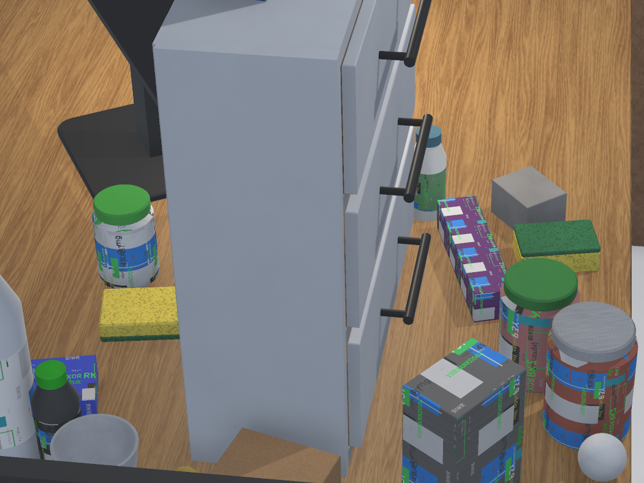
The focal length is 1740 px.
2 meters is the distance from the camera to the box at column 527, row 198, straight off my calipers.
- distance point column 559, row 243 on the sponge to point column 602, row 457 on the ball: 0.35 meters
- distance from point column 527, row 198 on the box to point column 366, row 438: 0.4 meters
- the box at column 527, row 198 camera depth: 2 meters
